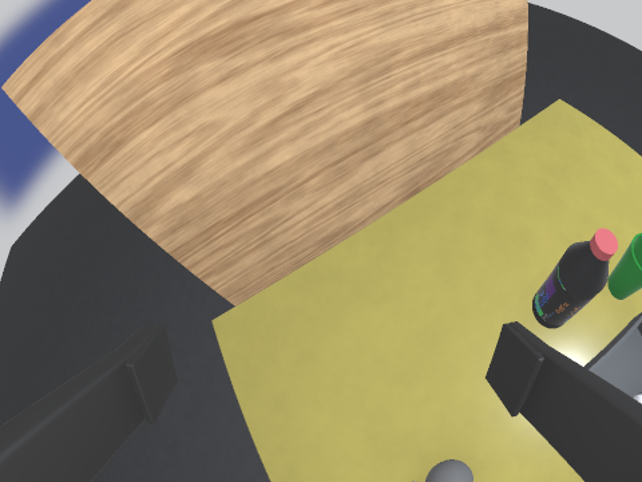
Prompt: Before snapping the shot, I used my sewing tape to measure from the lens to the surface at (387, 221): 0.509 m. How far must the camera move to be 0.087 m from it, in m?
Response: 0.422 m

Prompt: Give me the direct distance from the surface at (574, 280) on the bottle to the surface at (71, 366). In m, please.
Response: 2.537 m

